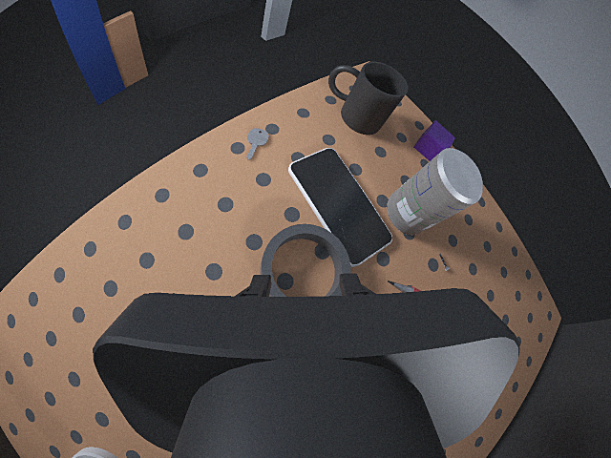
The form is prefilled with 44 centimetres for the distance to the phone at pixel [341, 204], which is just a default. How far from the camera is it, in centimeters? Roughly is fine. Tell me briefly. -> Close to 34 centimetres.
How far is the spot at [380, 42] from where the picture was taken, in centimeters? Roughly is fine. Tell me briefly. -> Roughly 175 centimetres from the viewpoint.
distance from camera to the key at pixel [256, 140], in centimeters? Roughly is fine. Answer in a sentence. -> The depth is 35 centimetres.
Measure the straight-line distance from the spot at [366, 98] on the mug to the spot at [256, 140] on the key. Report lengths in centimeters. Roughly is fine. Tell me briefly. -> About 15 centimetres.
